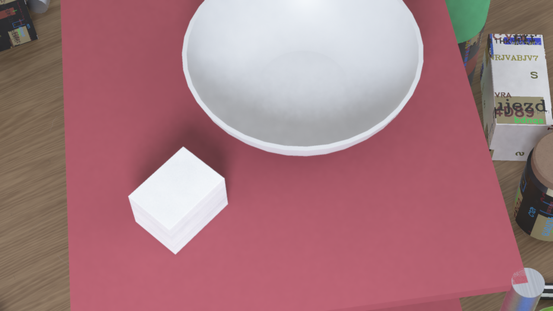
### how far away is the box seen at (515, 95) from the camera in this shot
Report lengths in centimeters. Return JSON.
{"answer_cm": 111.9}

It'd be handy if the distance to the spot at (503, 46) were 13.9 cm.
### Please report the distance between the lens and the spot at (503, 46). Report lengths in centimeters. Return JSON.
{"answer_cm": 115.5}

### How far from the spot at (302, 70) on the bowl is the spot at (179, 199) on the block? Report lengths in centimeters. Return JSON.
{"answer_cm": 14.7}

